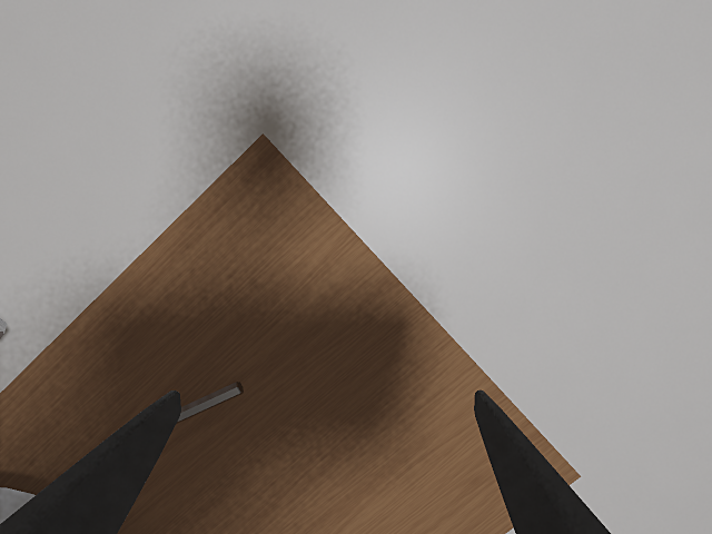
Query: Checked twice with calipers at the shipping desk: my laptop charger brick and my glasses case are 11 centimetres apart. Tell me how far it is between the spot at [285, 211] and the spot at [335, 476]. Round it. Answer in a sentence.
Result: I get 15 centimetres.
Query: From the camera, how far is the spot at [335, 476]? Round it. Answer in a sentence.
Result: The depth is 28 centimetres.
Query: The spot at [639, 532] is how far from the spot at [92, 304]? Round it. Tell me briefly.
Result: About 33 centimetres apart.
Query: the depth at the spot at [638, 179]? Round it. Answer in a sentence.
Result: Its depth is about 25 centimetres.
